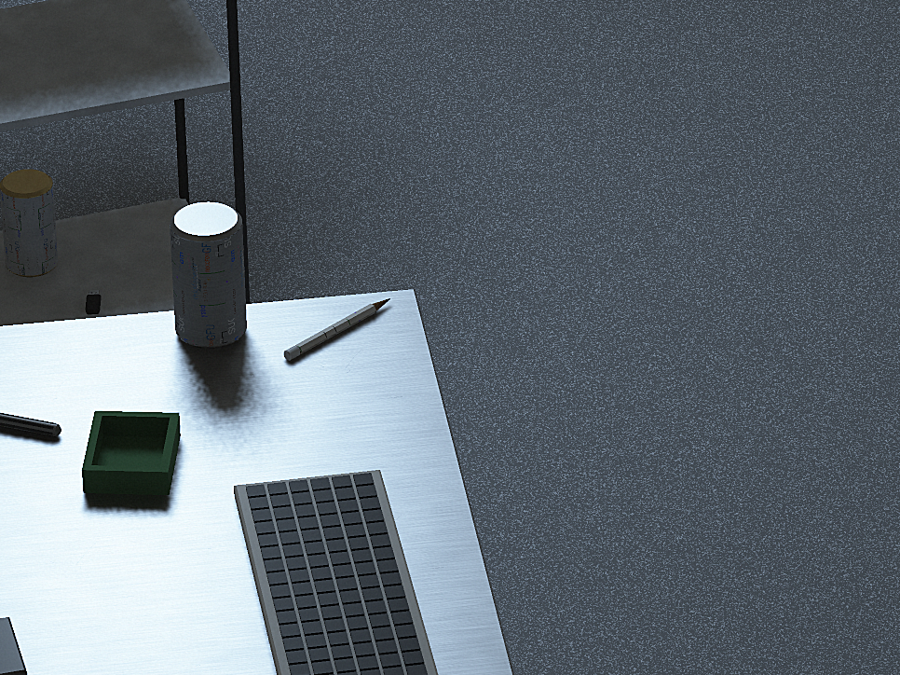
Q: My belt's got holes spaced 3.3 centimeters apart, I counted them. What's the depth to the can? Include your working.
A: Physical size ≈ 13.4 cm
Edges: (205, 202), (211, 347)
Size in the image = √((211 − 205)² + (347 − 202)²) = 145 px
Focal length ≈ 5060 px
Depth = focal length × physical size / size in the image = 5060 × 13.4 / 145 = 467.6 cm
